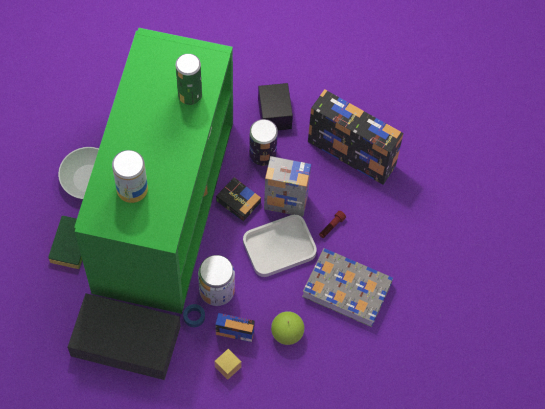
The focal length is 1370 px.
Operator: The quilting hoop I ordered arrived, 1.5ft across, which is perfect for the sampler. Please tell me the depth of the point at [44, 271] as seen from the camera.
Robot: approx. 10.4ft
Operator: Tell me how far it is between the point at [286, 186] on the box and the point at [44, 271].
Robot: approx. 2ft
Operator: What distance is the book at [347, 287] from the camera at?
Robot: approx. 10.3ft
